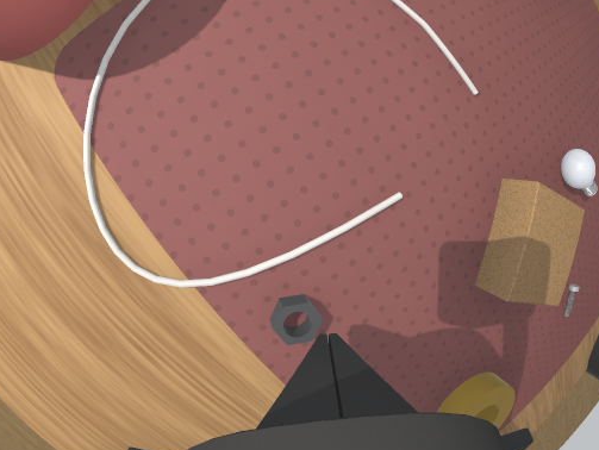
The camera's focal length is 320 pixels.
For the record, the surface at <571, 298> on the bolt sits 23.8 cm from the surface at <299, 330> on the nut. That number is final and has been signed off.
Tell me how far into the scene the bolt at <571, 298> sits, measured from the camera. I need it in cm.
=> approx. 19.5 cm
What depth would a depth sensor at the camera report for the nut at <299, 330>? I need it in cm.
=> approx. 14.6 cm
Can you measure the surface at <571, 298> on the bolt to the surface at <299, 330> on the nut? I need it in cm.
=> 23.8 cm
